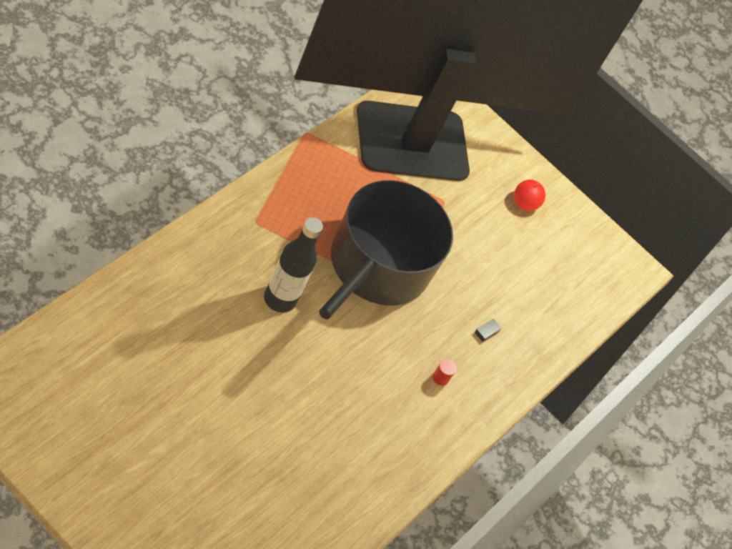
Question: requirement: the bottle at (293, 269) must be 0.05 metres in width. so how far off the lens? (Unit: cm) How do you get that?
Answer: Physical size ~ 5.8 cm
Endpoints: (279, 257), (311, 271)
Size in pixels = sqrt((311 - 279)**2 + (271 - 257)**2) = 35 px
Focal length ~ 1520 px
Depth = focal length * physical size / size in pixels = 1520 * 5.8 / 35 = 251.9 cm
